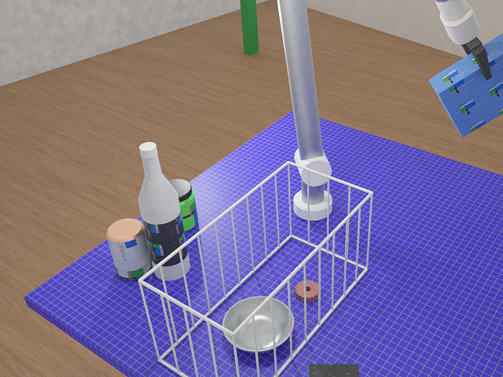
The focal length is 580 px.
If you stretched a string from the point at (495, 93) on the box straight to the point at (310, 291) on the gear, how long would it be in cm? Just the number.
58.8

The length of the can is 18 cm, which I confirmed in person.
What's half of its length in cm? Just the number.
9

